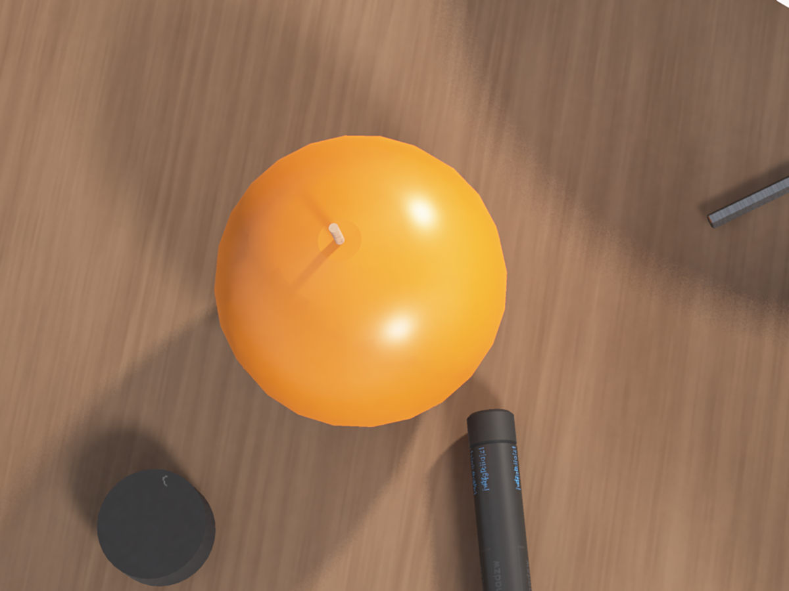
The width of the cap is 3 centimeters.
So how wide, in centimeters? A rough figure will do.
3 centimeters

